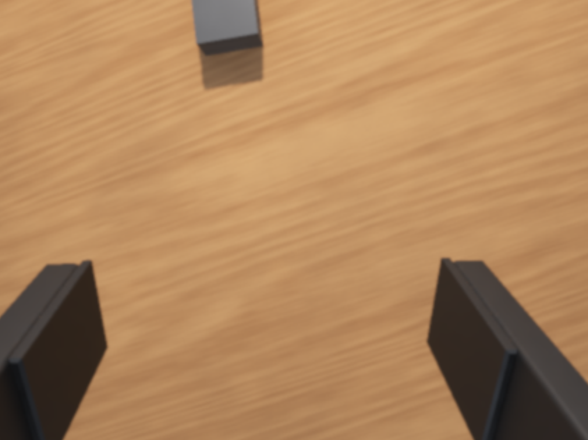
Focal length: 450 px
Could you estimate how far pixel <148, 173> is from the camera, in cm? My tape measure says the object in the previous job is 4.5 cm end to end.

22.1

